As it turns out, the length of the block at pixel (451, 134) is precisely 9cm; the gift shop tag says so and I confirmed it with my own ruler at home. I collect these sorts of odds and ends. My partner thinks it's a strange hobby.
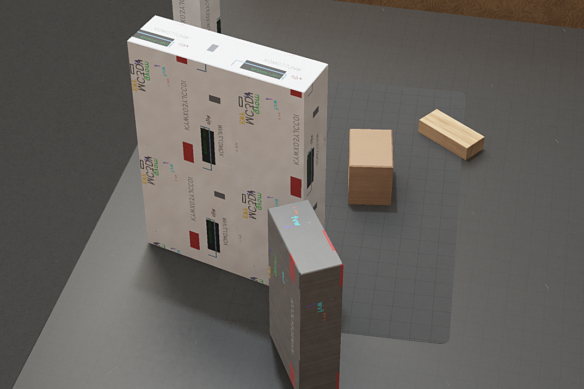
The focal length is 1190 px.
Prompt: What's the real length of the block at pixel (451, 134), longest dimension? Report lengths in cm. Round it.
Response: 9cm.

